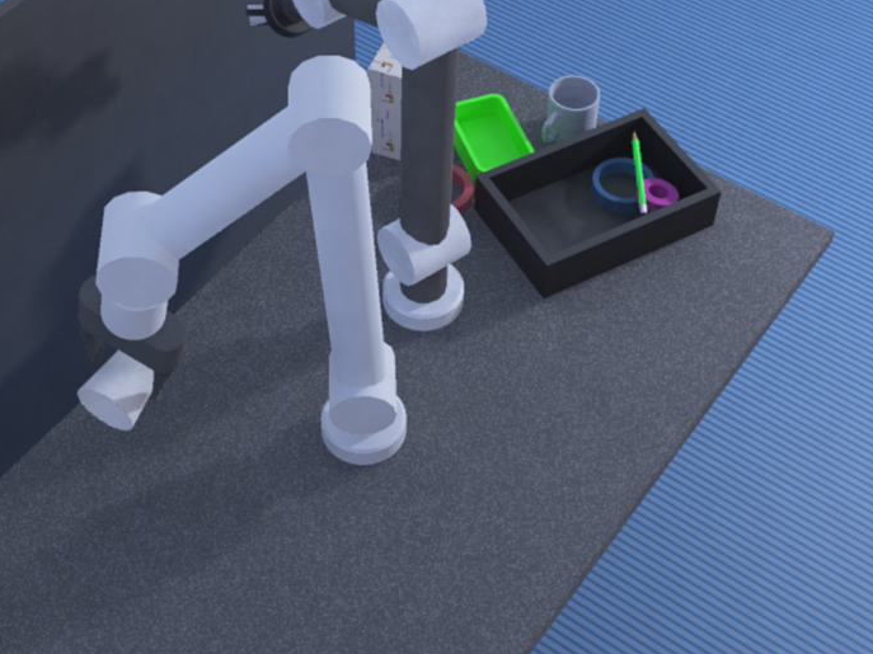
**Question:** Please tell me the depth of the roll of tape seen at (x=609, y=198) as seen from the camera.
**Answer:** 2.26 metres

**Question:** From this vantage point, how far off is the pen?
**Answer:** 2.23 metres

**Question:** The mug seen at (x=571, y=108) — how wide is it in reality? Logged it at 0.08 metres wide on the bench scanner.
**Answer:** 0.08 metres

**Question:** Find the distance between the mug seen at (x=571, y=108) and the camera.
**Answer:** 2.52 metres

